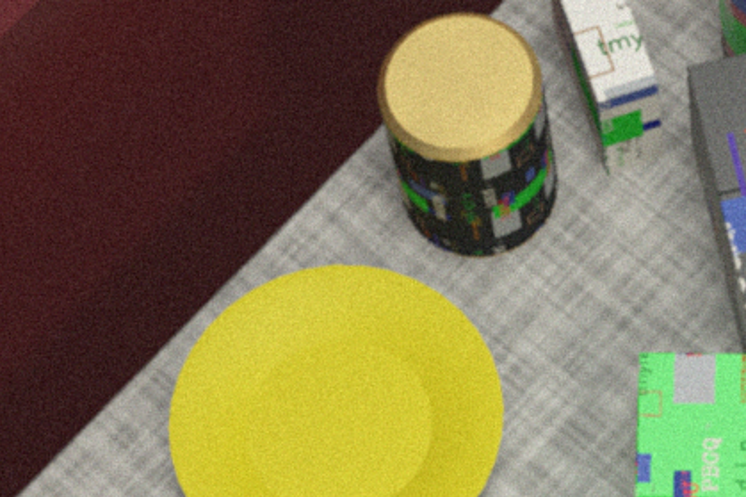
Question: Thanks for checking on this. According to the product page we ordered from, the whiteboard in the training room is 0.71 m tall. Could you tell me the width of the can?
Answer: 0.07 m

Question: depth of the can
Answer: 1.47 m

